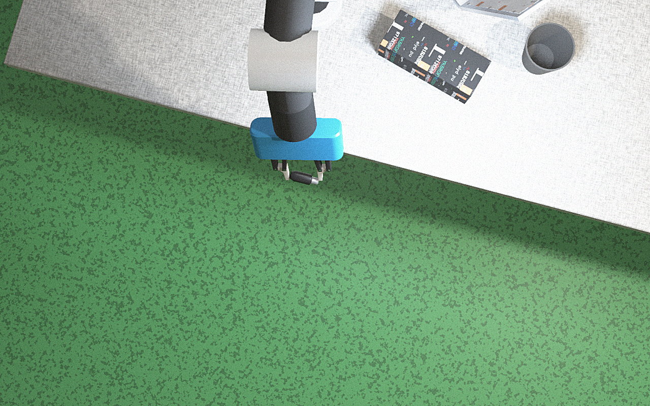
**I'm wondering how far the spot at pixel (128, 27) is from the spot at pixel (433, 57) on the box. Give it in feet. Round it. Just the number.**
2

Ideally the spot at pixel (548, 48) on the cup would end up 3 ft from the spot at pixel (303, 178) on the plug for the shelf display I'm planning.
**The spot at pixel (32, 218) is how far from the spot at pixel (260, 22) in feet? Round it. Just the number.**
4

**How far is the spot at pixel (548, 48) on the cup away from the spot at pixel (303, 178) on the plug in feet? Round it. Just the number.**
2

